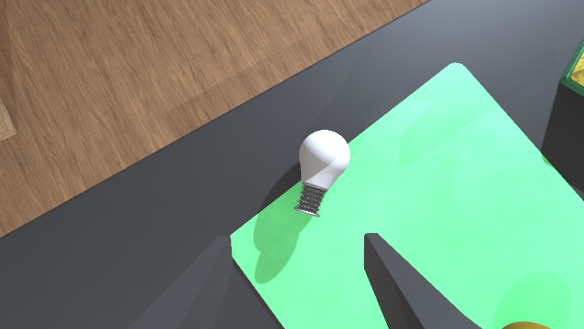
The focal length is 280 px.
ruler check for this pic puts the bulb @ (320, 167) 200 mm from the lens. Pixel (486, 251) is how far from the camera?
228 mm
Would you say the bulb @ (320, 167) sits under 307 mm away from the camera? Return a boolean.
True
